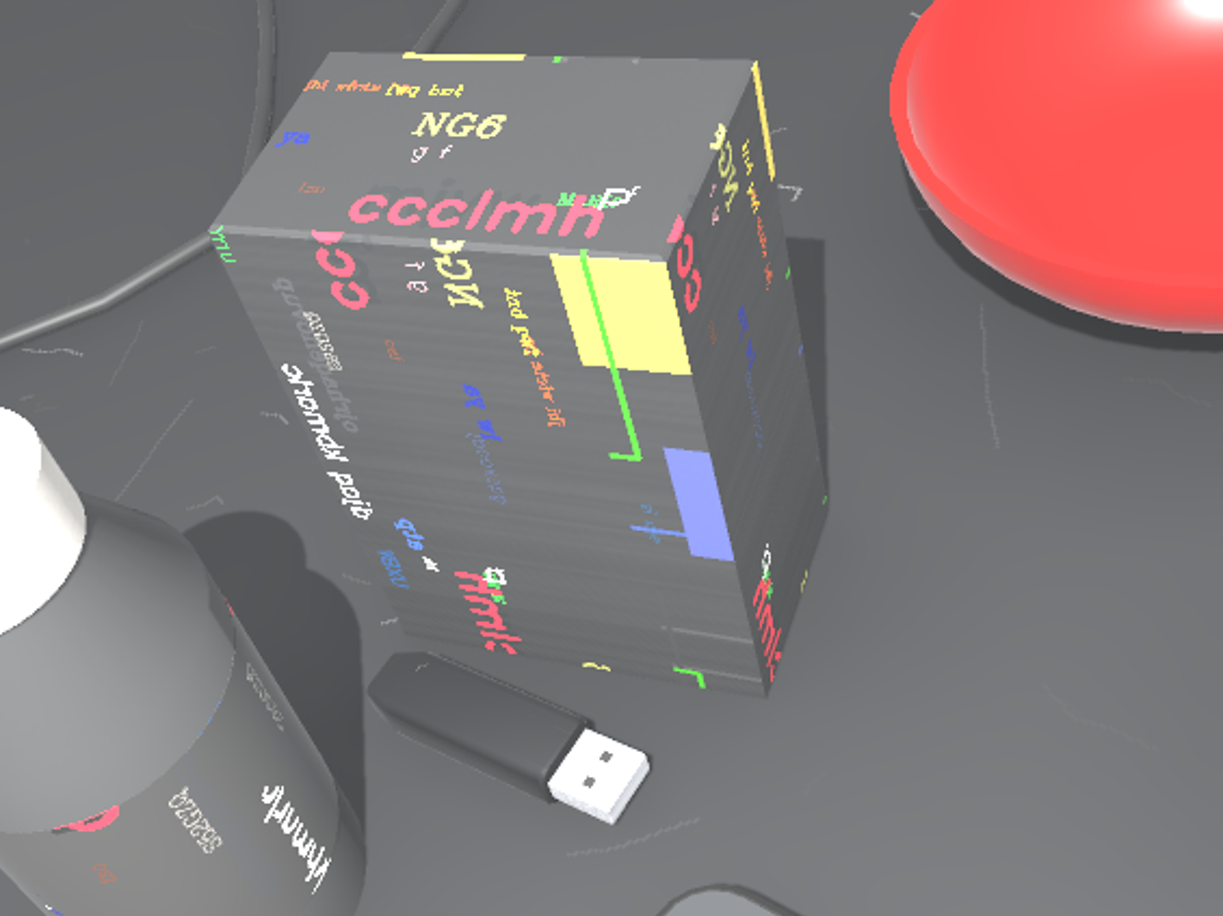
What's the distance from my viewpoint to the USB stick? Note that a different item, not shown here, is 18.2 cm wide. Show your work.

True size ≈ 1.5 cm
Edges: (486, 775), (524, 694)
Size in pixels = sqrt((524 - 486)^2 + (775 - 694)^2) = 89 px
Focal length ≈ 1670 px
Distance from the camera = focal length * true size / size in pixels = 1670 * 1.5 / 89 = 28.1 cm
